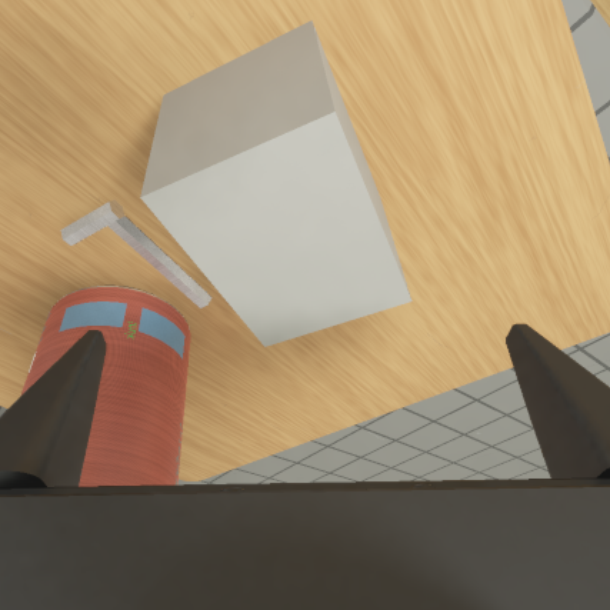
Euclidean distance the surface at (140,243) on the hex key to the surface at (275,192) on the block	10 centimeters
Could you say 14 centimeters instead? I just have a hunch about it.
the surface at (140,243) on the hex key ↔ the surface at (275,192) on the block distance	10 centimeters
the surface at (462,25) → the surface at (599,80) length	6 centimeters
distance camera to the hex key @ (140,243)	21 centimeters
